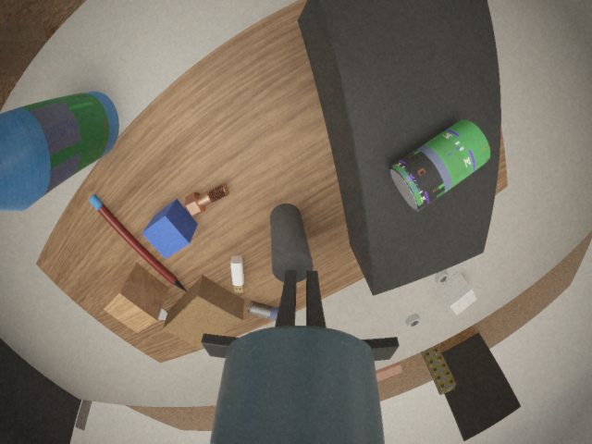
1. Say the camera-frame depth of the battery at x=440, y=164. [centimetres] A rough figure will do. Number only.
10
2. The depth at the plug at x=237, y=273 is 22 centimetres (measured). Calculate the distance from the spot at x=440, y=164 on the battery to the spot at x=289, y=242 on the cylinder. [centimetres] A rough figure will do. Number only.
10
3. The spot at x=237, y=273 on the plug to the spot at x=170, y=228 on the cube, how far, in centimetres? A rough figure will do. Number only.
8
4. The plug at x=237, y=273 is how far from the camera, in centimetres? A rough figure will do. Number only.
22
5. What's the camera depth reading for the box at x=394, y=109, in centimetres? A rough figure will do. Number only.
11
